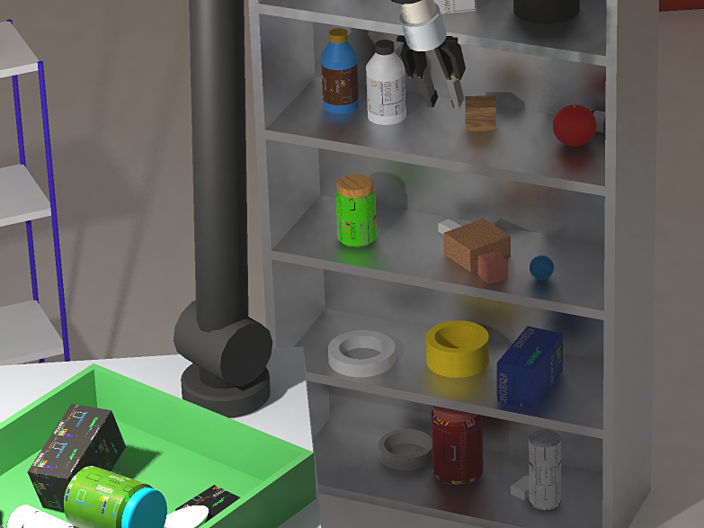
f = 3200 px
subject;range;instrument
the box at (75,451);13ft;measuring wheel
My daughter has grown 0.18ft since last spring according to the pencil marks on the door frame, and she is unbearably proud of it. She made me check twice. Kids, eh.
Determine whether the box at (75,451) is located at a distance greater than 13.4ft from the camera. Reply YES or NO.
NO
